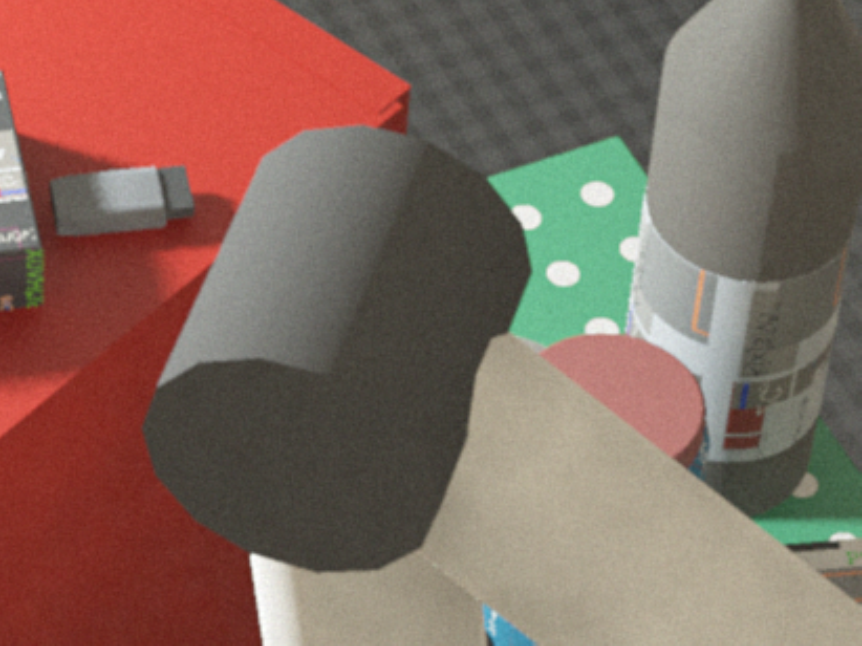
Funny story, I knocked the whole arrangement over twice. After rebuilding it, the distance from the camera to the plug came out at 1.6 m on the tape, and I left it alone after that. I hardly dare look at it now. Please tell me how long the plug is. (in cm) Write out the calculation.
Depth = 160.0 cm, as given
Endpoints: (53, 207), (189, 193)
Span in the image = sqrt((189 - 53)**2 + (207 - 193)**2) = 137 px
Focal length ~ 4480 px
True span = depth * span in the image / focal length = 160.0 * 137 / 4480 = 4.9 cm
